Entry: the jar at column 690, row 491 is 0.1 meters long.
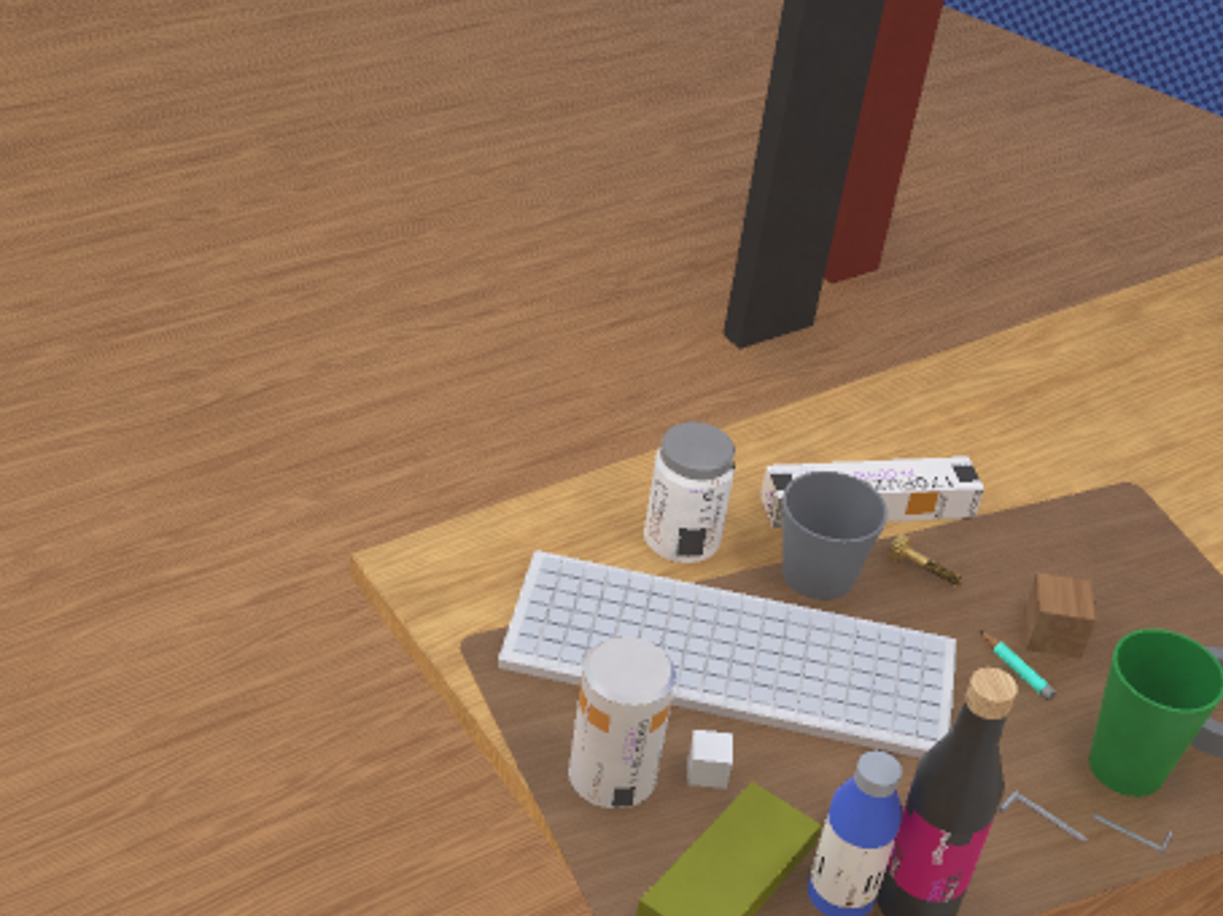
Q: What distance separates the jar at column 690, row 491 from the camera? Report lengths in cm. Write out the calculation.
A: True size = 10.0 cm, as given
Edge pixels: (679, 561), (702, 423)
Apparent size = sqrt((702 - 679)^2 + (561 - 423)^2) = 140 px
Focal length ≈ 1880 px
Depth = focal length * true size / apparent size = 1880 * 10.0 / 140 = 134.3 cm
